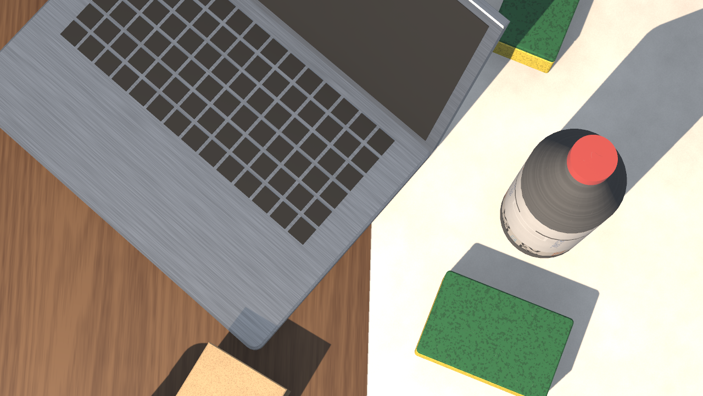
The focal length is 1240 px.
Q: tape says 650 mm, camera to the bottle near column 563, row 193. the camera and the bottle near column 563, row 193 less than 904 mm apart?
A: yes
